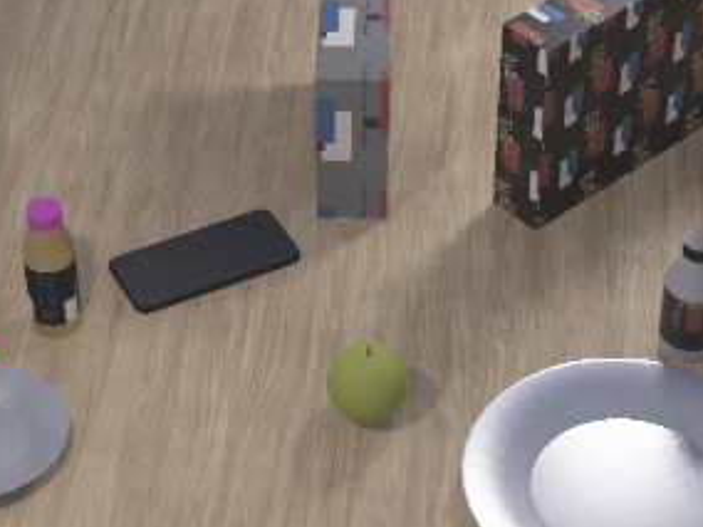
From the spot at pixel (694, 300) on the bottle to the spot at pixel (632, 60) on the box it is 0.26 m.
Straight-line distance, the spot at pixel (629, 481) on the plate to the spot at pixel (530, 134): 0.34 m.
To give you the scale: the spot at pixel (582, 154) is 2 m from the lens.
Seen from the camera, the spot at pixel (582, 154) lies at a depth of 2 m.
